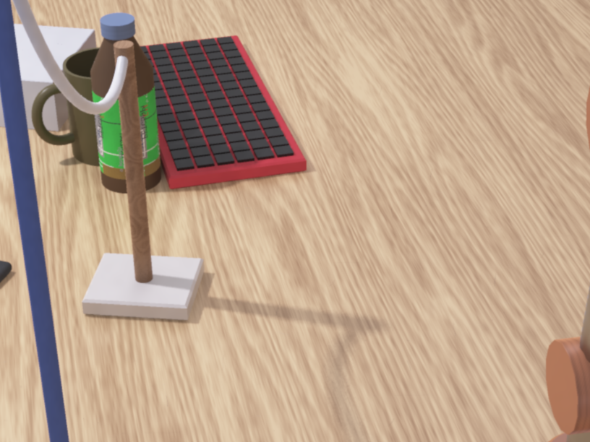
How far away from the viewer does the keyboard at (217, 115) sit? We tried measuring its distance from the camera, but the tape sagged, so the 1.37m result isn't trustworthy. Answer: about 1.355m
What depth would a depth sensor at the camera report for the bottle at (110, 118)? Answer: about 1.222m
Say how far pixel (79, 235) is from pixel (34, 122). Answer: about 0.141m
